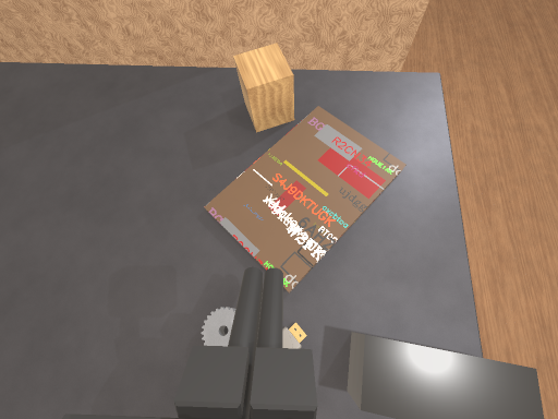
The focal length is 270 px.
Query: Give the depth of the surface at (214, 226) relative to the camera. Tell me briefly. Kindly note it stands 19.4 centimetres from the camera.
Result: The surface at (214, 226) is at a depth of 19.4 centimetres.
